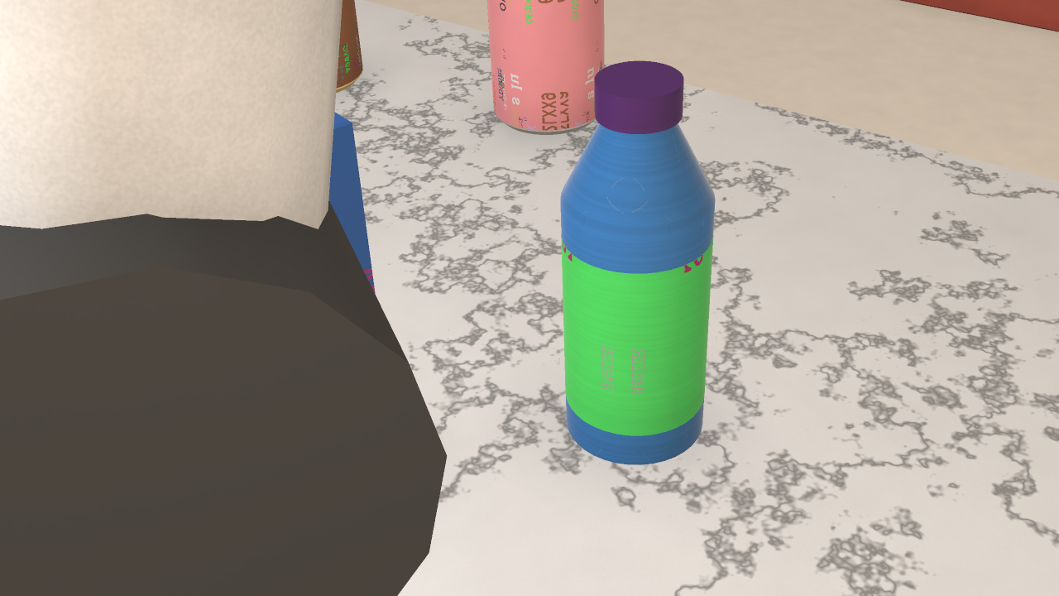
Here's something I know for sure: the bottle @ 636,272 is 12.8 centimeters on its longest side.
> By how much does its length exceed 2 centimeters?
10.8 centimeters
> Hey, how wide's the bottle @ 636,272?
4.4 centimeters
